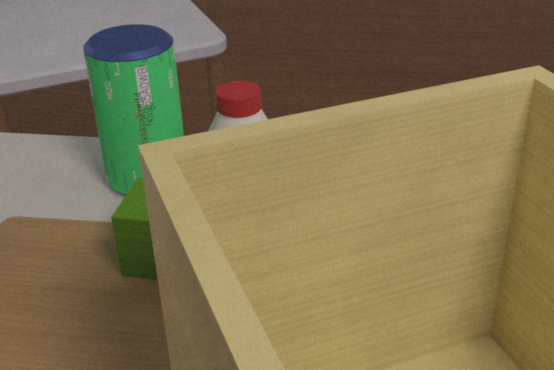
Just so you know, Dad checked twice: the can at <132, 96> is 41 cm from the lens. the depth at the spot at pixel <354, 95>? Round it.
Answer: 164 cm
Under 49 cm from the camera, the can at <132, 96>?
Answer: yes
